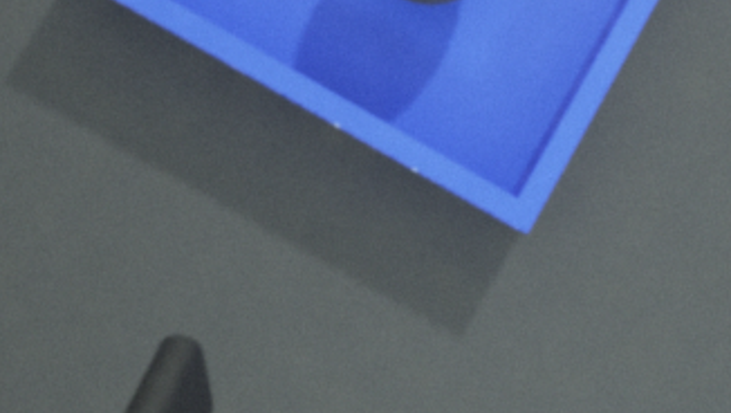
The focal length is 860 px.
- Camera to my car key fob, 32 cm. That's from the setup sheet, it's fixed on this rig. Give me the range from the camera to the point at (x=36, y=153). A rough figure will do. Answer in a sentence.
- That's 28 cm.
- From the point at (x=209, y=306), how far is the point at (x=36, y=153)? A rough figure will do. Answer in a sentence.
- The distance is about 7 cm.
